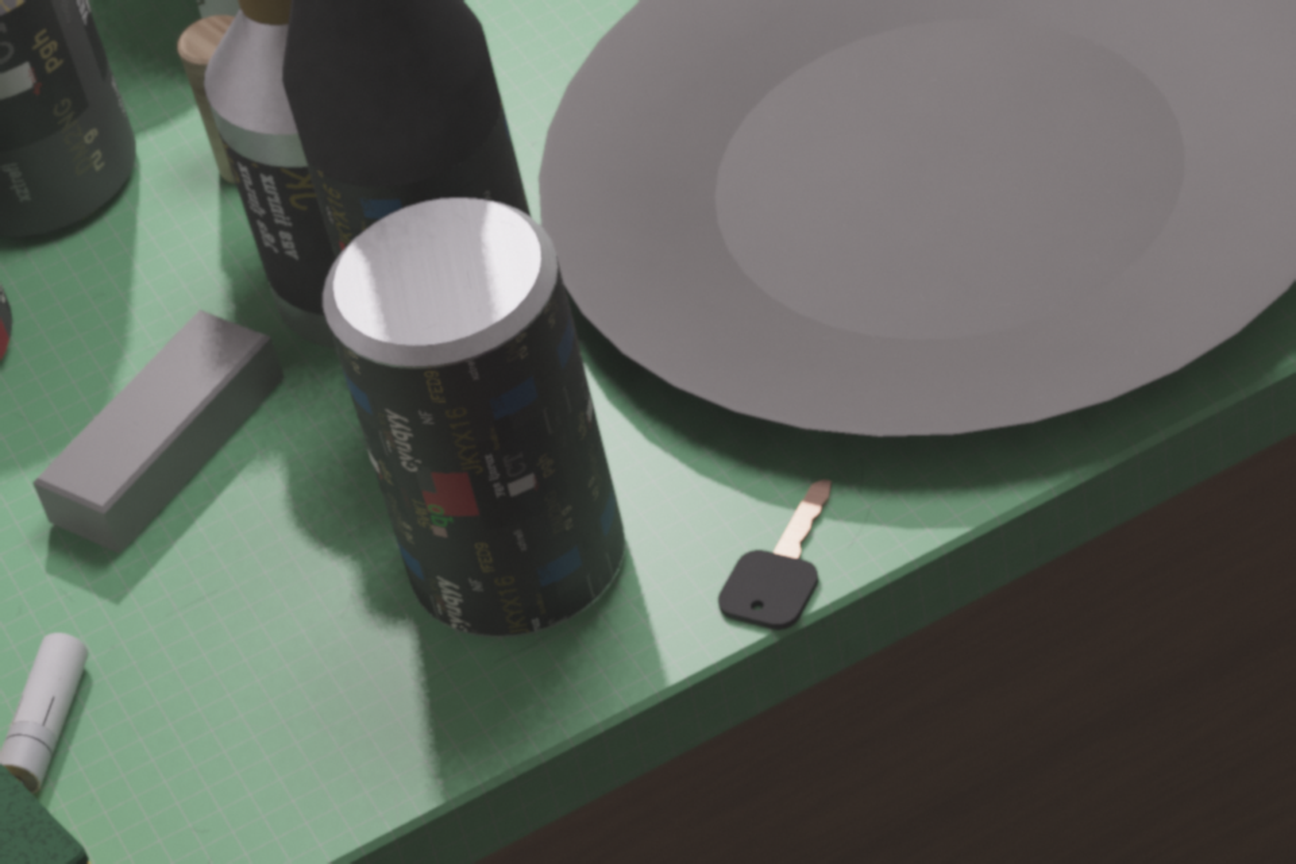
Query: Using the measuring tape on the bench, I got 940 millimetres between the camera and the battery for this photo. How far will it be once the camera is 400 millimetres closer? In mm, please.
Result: 540 millimetres
